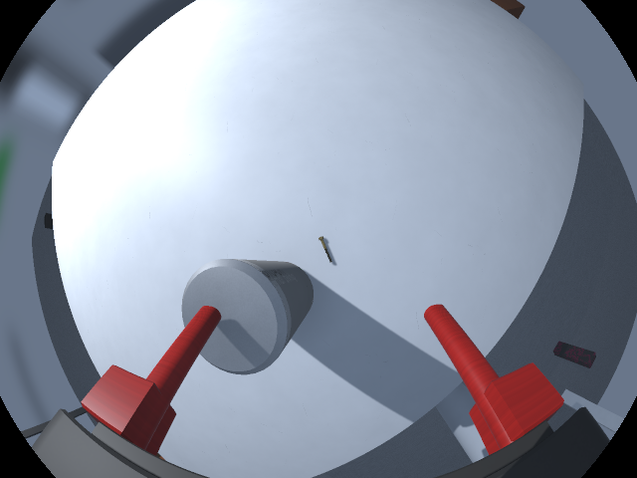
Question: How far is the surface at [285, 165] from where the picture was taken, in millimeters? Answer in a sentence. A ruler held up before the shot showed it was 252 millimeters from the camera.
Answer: The surface at [285, 165] sits 252 millimeters from the camera.

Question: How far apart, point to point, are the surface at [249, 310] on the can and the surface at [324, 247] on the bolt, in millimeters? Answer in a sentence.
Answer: Between the surface at [249, 310] on the can and the surface at [324, 247] on the bolt, the distance is 136 millimeters.

